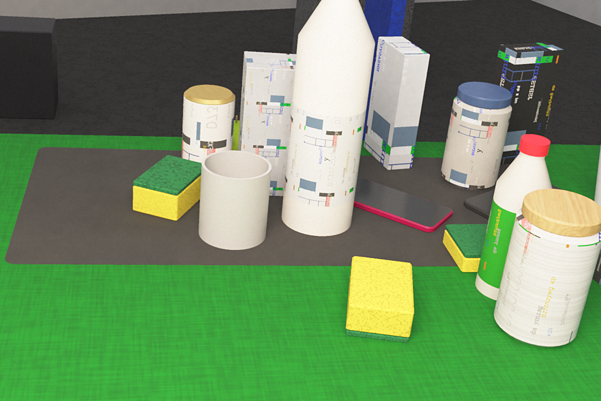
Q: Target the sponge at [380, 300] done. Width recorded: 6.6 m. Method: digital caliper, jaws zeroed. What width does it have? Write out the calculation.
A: 6.6 m can't be right, so I'll go by the picture.
Distance from the camera ≈ 87.2 cm
Opposite edges: (348, 295), (413, 303)
Size in the image = √((413 - 348)² + (303 - 295)²) = 65 px
Focal length ≈ 870 px
Real size = distance from the camera × size in the image / focal length = 87.2 × 65 / 870 = 6.5 cm
